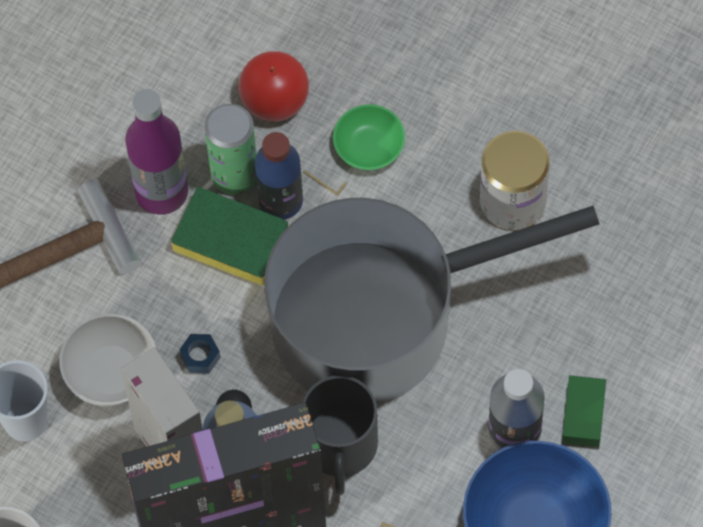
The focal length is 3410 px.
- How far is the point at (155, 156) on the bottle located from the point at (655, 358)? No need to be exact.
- 0.6 meters
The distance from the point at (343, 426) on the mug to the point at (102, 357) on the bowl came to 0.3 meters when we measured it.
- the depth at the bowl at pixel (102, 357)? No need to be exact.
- 4.1 meters
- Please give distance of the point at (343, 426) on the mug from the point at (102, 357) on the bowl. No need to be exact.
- 0.3 meters
